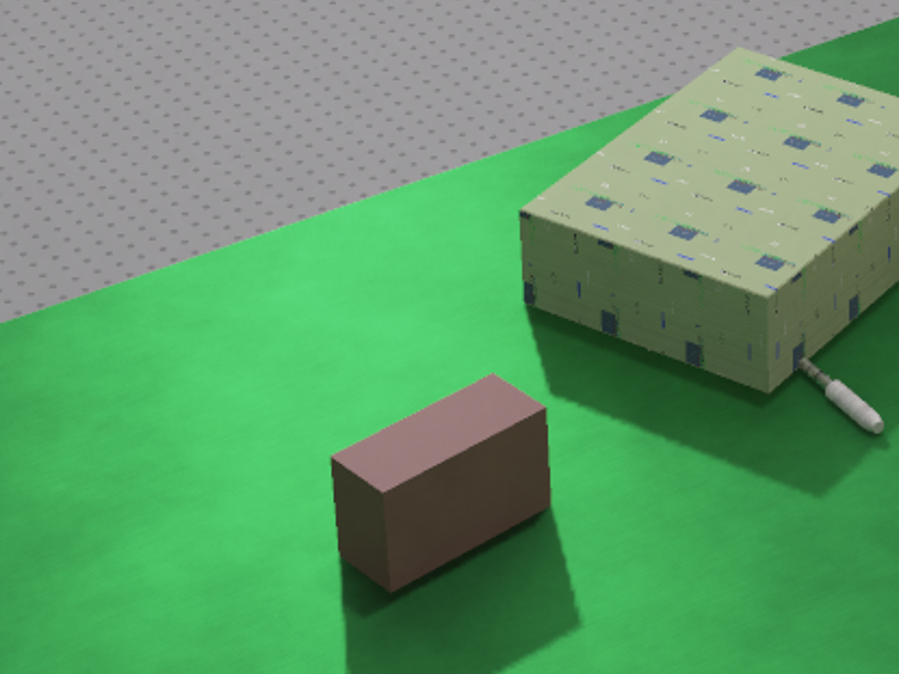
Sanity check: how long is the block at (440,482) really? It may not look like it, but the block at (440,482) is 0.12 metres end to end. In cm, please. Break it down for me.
Real size = 12.0 cm (from the question)
So the length is 12.0 cm.
